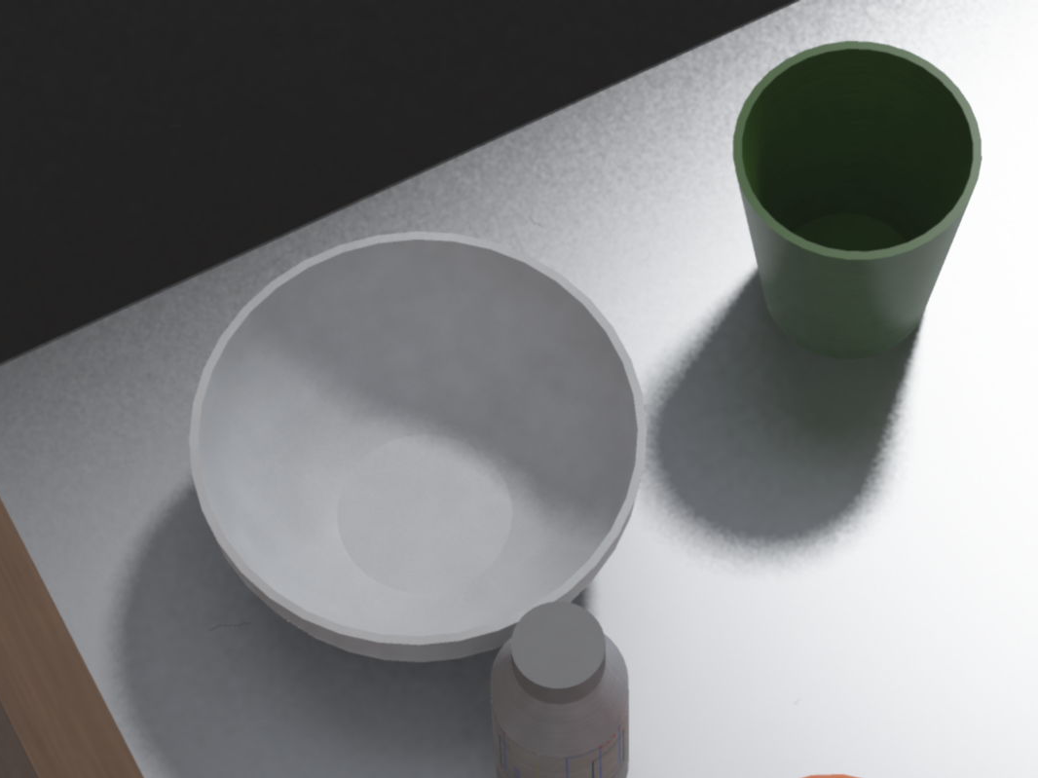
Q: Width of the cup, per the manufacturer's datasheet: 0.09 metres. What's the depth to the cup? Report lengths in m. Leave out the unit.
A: 2.08
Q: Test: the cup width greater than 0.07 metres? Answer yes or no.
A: Yes.
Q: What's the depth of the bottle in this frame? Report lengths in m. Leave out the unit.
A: 1.9
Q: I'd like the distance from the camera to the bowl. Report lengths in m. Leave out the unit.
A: 2.06
